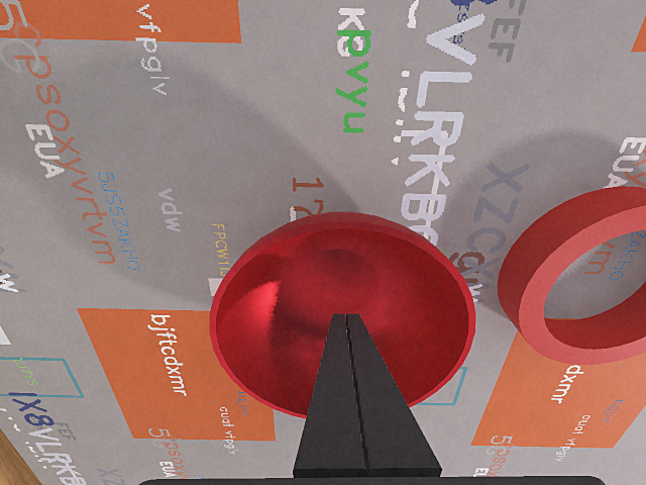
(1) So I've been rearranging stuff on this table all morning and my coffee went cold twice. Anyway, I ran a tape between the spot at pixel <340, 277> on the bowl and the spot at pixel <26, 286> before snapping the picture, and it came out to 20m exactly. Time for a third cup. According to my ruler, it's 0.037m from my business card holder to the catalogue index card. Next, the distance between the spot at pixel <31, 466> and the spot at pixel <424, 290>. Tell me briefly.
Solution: ~0.384m
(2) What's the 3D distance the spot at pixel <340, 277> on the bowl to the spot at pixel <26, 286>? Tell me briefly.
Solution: Roughly 0.192m. The 20m figure must have the wrong number or unit.
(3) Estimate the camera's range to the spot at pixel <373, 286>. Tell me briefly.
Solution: Close to 0.185m.
